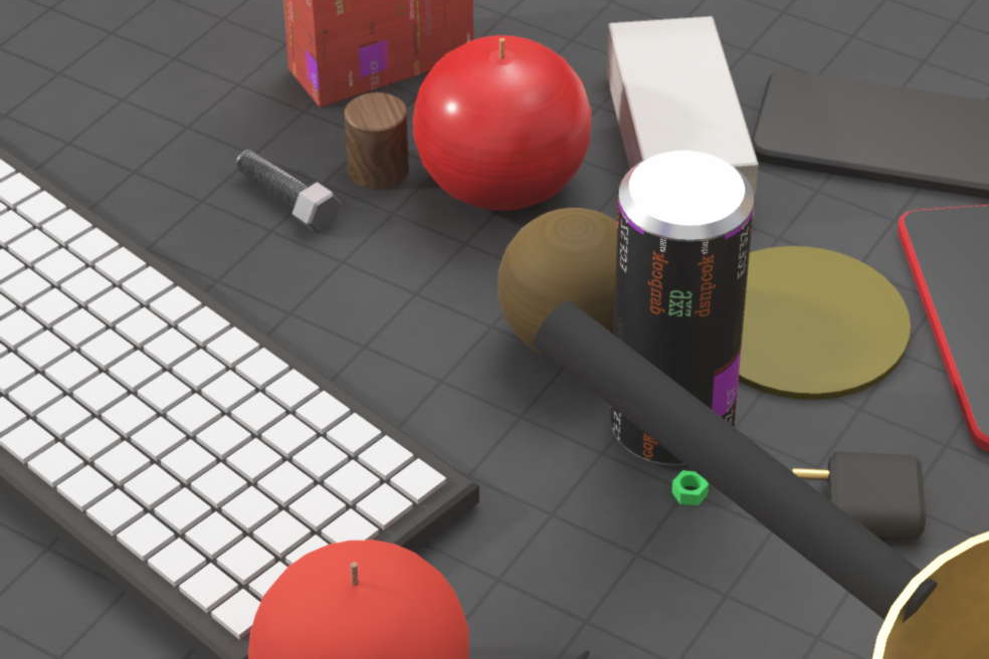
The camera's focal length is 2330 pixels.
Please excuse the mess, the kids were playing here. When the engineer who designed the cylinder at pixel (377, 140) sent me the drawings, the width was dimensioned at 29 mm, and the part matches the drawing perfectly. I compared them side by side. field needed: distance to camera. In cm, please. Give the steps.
Physical size: about 2.9 cm (given)
Endpoints: (347, 141), (407, 139)
Apparent size = sqrt((407 - 347)^2 + (141 - 139)^2) = 60 px
Depth = focal length * physical size / apparent size = 2330 * 2.9 / 60 = 112.6 cm
